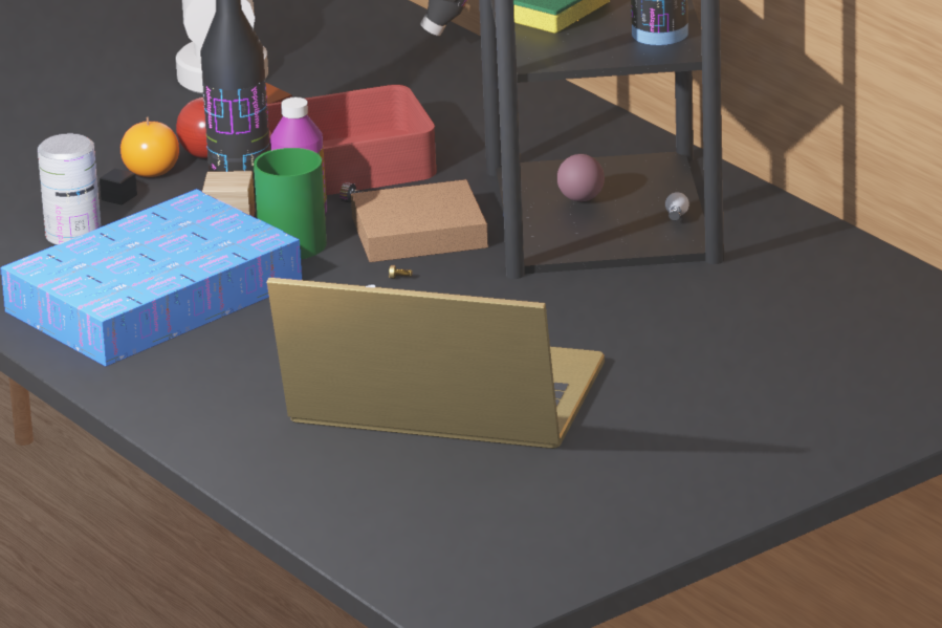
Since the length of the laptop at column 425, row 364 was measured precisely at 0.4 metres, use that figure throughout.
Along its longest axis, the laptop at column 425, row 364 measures 0.4 metres.
